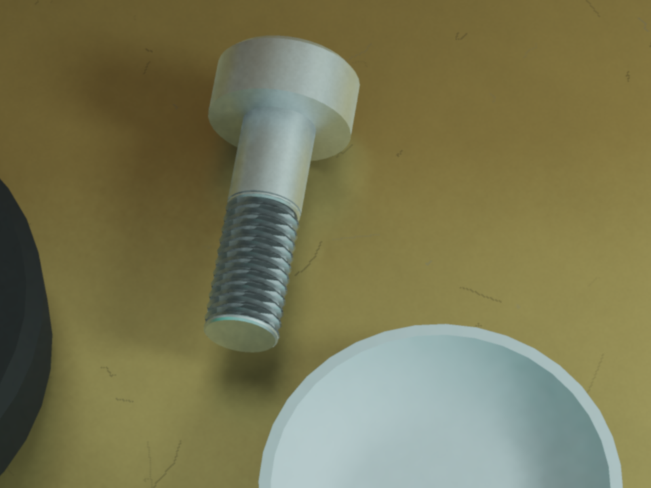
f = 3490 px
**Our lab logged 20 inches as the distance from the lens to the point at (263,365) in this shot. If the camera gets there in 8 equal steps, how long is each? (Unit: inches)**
2.5 inches

